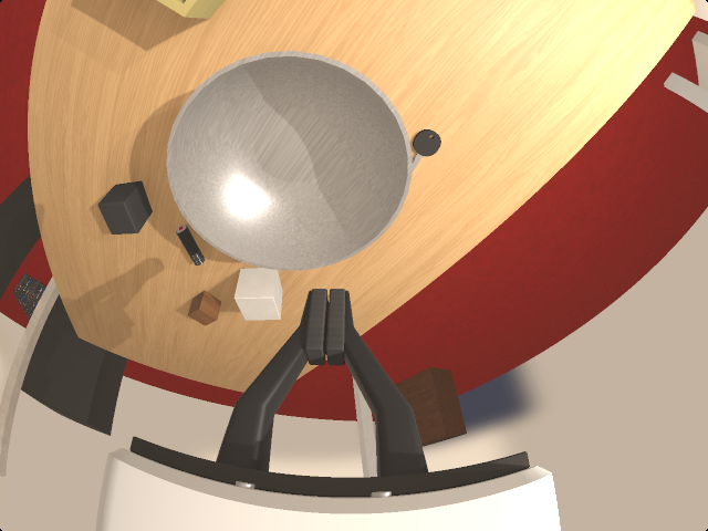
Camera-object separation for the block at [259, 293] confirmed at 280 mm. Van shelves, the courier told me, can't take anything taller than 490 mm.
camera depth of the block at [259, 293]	280 mm
